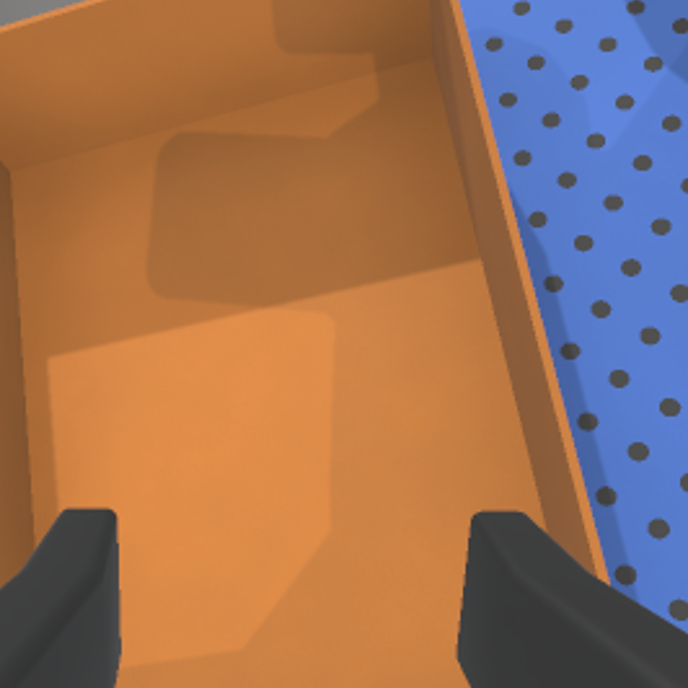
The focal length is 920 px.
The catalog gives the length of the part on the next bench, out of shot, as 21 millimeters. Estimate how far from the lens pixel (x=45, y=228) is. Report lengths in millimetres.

314

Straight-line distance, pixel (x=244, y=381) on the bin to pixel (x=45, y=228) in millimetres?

94

